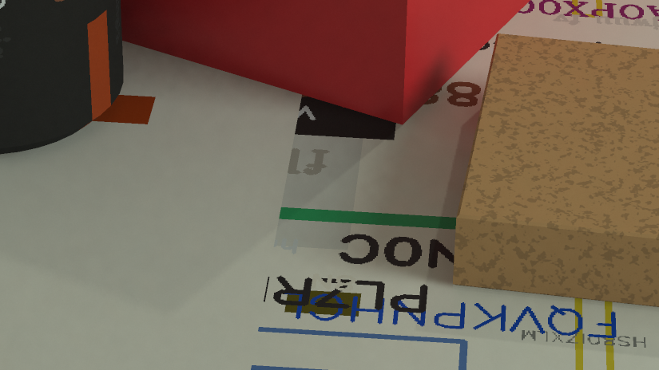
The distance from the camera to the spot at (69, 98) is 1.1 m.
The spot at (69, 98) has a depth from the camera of 1.1 m.
